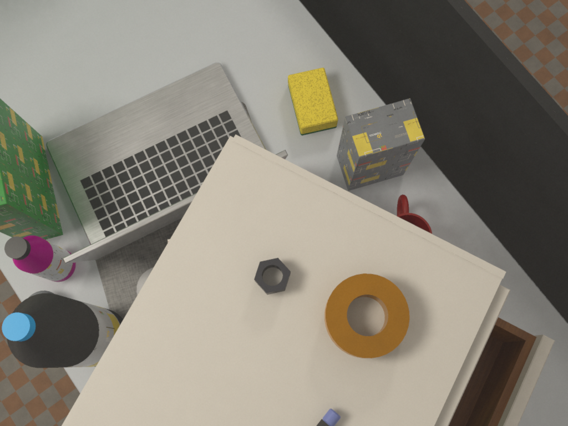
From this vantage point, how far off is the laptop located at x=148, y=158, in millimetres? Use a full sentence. The distance from the camera to the laptop located at x=148, y=158 is 1045 mm.
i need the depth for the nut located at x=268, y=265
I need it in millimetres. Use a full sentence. The z-distance from the camera to the nut located at x=268, y=265 is 514 mm.
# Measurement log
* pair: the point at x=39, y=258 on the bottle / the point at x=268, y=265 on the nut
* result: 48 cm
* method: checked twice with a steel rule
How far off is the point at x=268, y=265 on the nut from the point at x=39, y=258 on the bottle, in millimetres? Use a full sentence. The 3D distance between the point at x=39, y=258 on the bottle and the point at x=268, y=265 on the nut comes to 480 mm.
